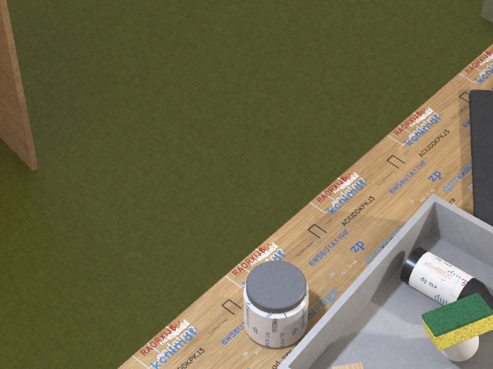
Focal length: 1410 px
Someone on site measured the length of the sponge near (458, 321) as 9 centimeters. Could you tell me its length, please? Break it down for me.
Actual size = 9.0 cm (from the question)
So the length is 9.0 cm.
